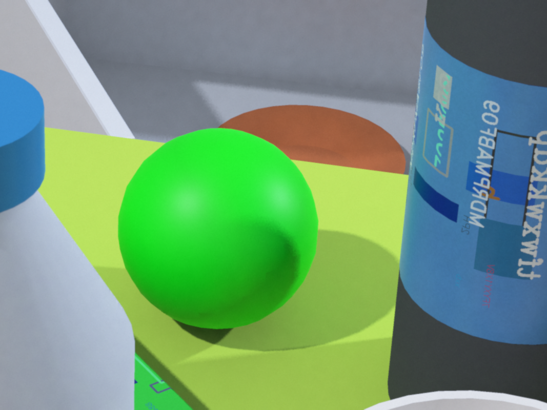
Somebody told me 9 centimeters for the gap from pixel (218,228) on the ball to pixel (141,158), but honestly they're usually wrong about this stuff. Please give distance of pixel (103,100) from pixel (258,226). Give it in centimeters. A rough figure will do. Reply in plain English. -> Around 62 centimeters.
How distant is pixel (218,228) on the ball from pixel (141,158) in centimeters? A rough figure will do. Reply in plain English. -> They're about 12 centimeters apart.
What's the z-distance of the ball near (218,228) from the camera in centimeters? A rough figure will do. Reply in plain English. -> It's 53 centimeters away.
